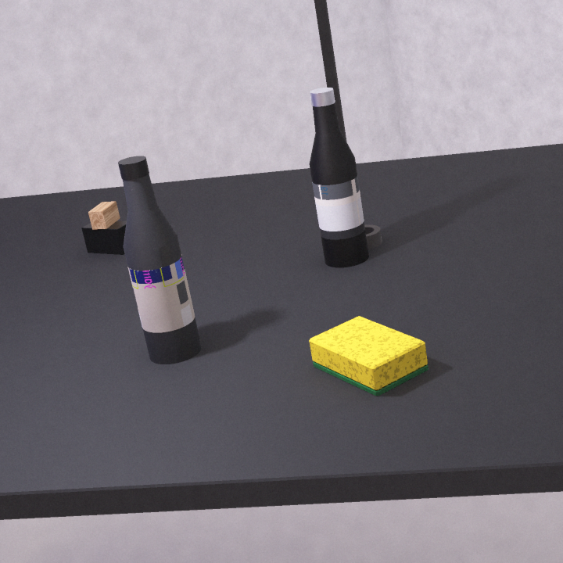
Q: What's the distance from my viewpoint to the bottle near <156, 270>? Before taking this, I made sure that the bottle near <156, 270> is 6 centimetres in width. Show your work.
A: True size = 6.0 cm (your figure)
Endpoints: (127, 266), (181, 253)
Size in pixels = sqrt((181 - 127)^2 + (266 - 253)^2) = 56 px
Focal length: about 1040 px
Distance from the camera = focal length * true size / size in pixels = 1040 * 6.0 / 56 = 111.4 cm
